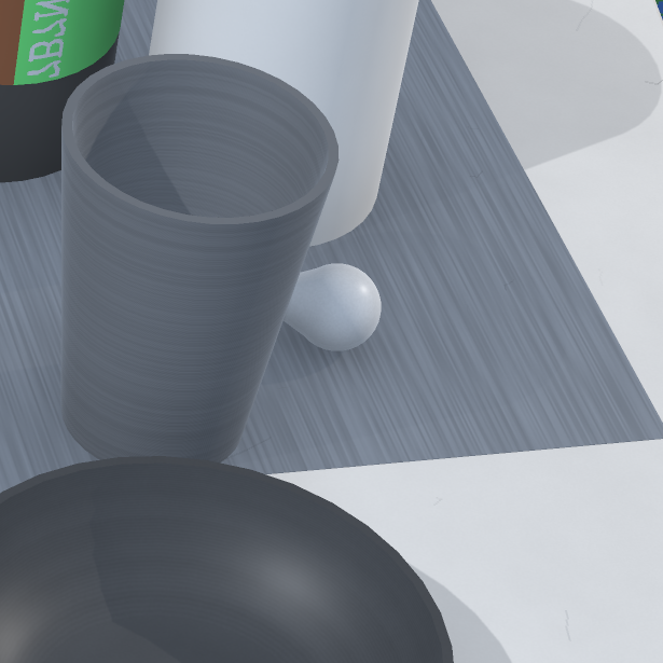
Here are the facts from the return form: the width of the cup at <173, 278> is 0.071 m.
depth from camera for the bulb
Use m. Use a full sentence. The distance from the camera to the bulb is 1.137 m.
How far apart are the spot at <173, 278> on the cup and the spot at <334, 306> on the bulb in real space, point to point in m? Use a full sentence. The Euclidean distance from the spot at <173, 278> on the cup to the spot at <334, 306> on the bulb measures 0.111 m.
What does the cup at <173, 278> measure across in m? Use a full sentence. The physical width of the cup at <173, 278> comes out to 0.071 m.
